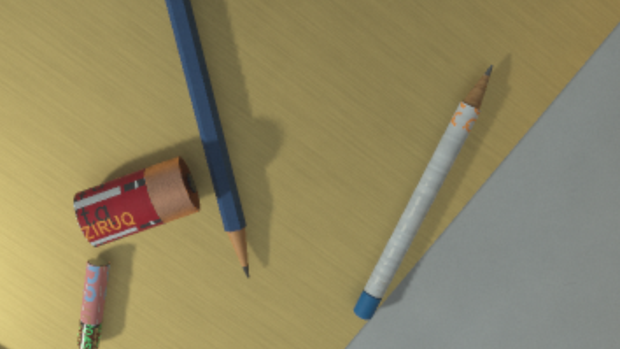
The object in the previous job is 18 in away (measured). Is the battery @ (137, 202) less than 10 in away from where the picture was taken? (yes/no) no
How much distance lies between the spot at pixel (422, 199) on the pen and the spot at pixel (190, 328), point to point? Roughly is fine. 5 in
